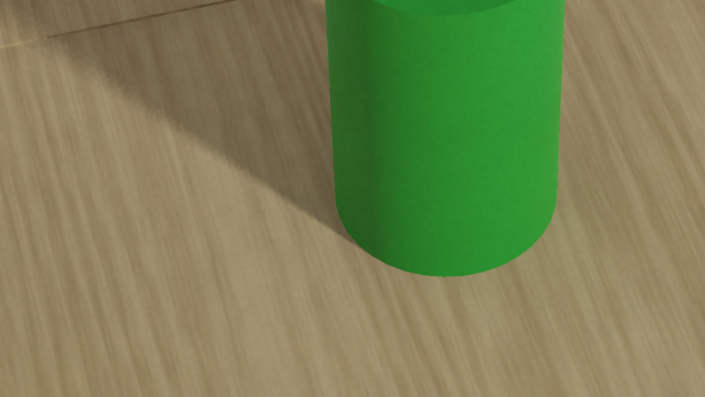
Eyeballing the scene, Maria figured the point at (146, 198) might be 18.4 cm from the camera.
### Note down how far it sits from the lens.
34.7 cm

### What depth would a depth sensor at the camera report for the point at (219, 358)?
33 cm

